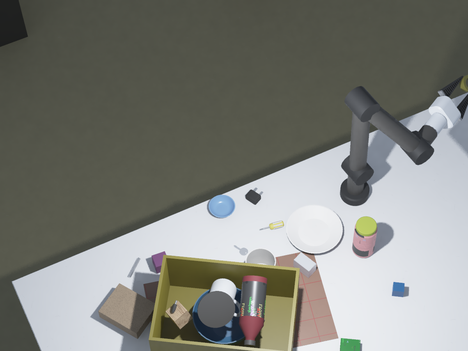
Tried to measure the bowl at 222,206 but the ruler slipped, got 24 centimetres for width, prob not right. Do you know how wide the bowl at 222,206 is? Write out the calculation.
Depth ≈ 359.3 cm
Edges: (208, 206), (234, 206)
Size in the image = 234 − 208 = 26 px
Focal length ≈ 1200 px
Real size = depth × size in the image ÷ focal length = 359.3 × 26 ÷ 1200 = 7.8 cm
